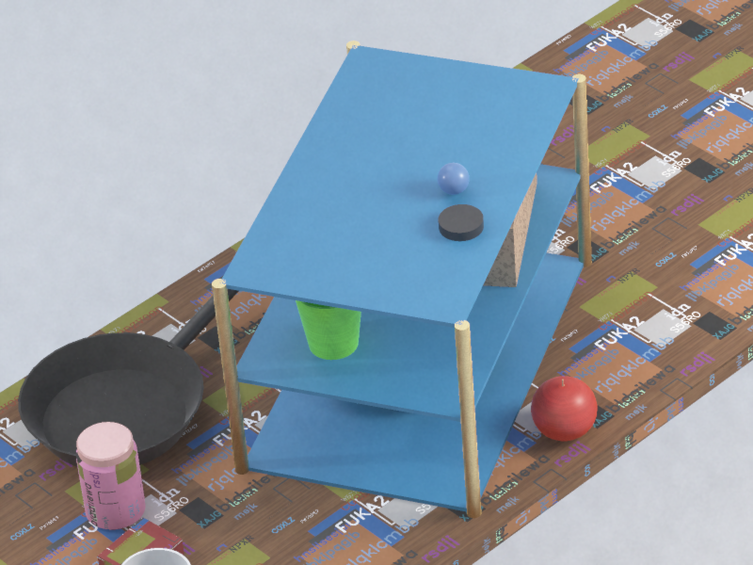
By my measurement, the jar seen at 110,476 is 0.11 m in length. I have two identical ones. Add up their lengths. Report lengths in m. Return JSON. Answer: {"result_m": 0.22}
